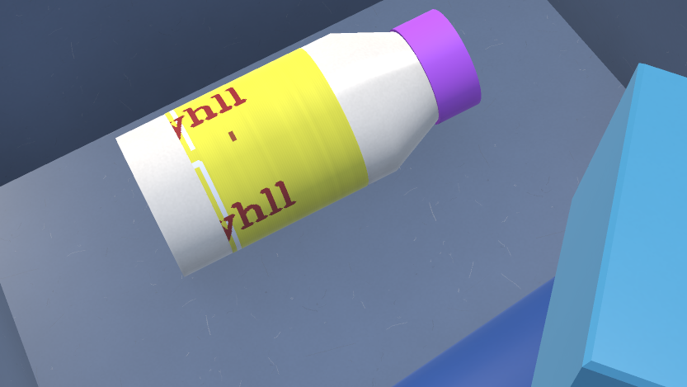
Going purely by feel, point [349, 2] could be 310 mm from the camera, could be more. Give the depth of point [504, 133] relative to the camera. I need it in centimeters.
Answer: 37.3
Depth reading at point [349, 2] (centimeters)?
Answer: 40.5
